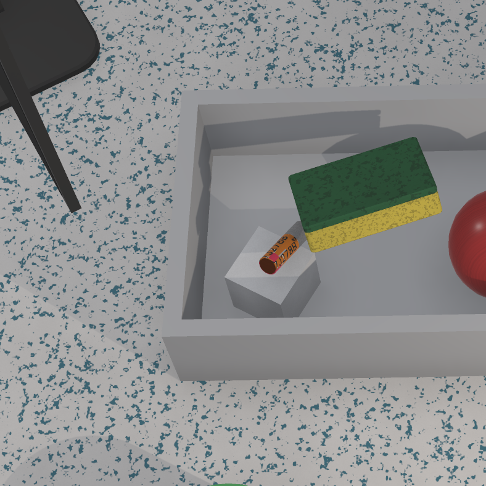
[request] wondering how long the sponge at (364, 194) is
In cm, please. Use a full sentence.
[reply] The true length of the sponge at (364, 194), not its pixel size, is 10 cm.
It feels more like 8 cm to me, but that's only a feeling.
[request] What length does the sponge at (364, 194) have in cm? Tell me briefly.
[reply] Along its longest axis, the sponge at (364, 194) measures 10 cm.
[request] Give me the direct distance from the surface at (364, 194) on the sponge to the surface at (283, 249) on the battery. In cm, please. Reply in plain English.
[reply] Straight-line distance, the surface at (364, 194) on the sponge to the surface at (283, 249) on the battery: 7 cm.
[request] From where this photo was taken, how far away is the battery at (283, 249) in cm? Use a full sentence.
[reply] The distance between the lens and the battery at (283, 249) is 115 cm.
